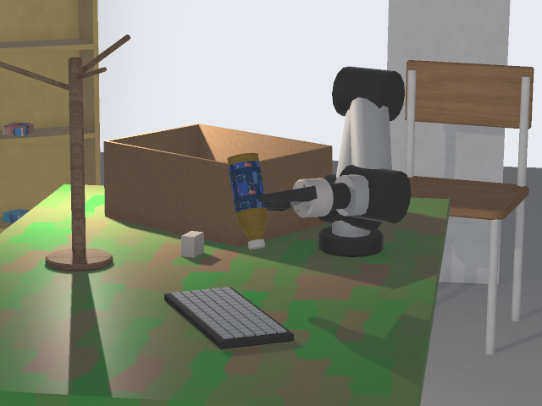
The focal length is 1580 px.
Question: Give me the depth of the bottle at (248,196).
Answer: 2.89 metres

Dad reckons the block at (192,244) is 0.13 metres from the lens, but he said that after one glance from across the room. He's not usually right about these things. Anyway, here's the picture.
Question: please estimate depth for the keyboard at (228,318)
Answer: 2.7 metres

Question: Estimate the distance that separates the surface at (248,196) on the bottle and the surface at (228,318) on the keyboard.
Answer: 0.28 metres

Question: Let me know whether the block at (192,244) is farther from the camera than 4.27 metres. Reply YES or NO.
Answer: NO

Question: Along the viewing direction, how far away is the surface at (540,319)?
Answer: 5.3 metres

